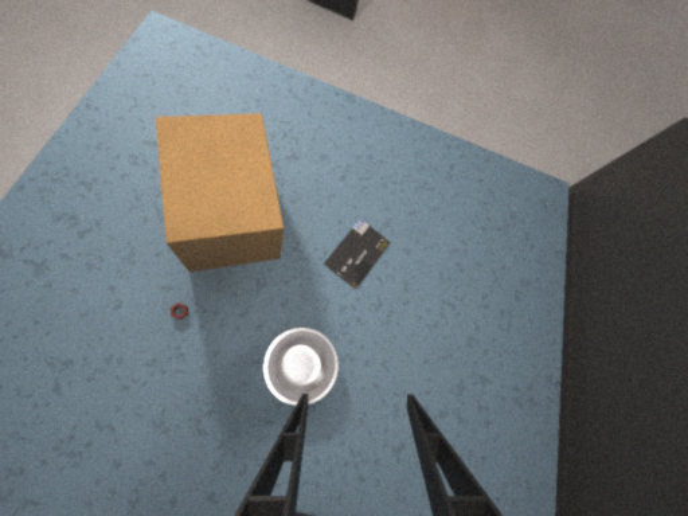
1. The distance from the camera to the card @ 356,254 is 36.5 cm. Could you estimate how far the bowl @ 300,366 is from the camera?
About 31.4 cm.
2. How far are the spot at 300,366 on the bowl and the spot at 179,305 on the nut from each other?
About 12.4 cm.
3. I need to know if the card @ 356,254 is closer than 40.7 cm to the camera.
Yep.
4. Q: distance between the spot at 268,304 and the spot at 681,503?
About 36.6 cm.
